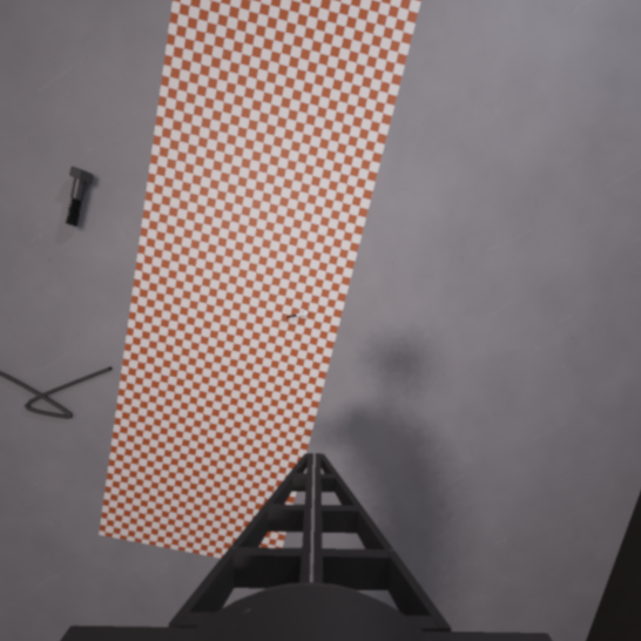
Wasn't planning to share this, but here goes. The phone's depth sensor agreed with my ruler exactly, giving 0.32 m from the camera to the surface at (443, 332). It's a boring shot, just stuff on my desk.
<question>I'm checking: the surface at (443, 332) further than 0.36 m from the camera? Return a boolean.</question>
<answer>false</answer>
